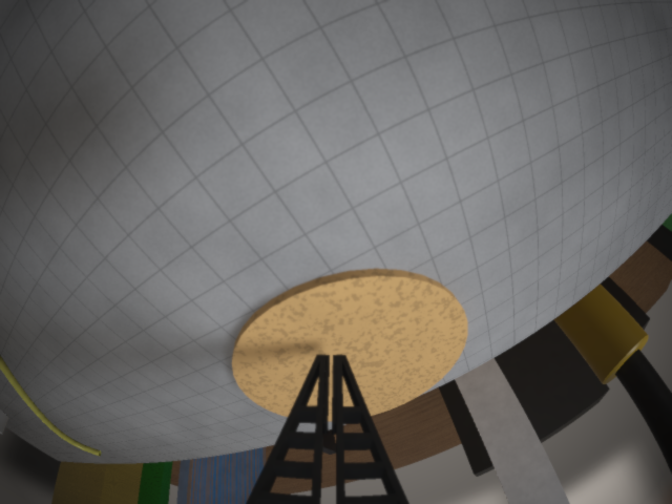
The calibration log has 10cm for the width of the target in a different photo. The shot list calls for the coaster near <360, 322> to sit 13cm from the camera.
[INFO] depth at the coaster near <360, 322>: 10cm
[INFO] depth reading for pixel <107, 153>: 6cm
